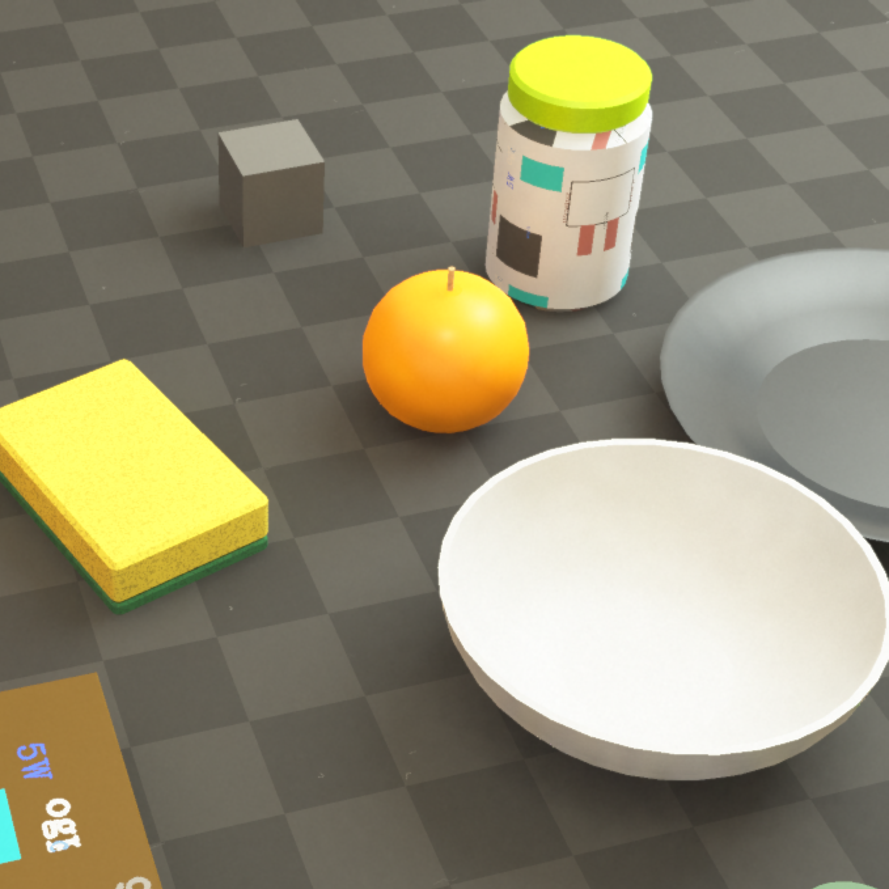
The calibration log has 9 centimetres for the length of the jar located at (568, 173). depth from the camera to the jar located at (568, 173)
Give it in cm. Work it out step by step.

Physical size = 9.0 cm (as stated)
Edges: (553, 310), (584, 37)
Apparent size = √((584 − 553)² + (310 − 37)²) = 275 px
Focal length ≈ 1950 px
Depth = focal length × physical size / apparent size = 1950 × 9.0 / 275 = 63.8 cm
